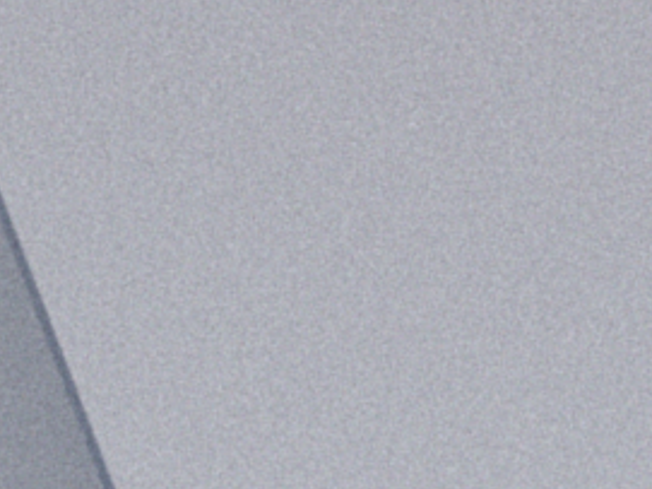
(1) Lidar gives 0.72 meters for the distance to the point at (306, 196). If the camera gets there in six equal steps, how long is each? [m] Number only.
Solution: 0.12
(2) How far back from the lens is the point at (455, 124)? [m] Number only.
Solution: 0.729
